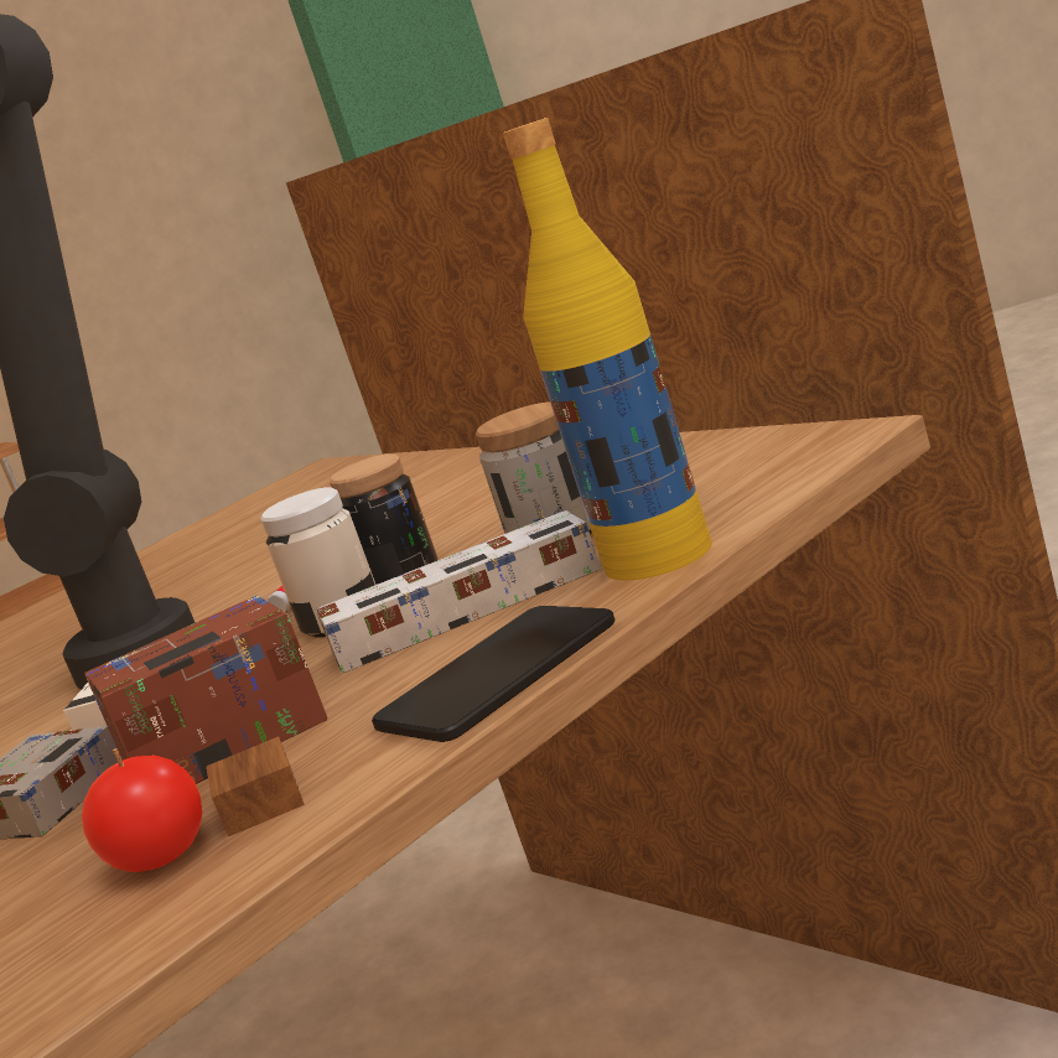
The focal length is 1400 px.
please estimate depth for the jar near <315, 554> 39.8 inches
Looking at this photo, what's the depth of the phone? 33.1 inches
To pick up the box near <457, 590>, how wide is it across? 1.9 inches
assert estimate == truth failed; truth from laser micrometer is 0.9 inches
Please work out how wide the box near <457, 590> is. 0.9 inches
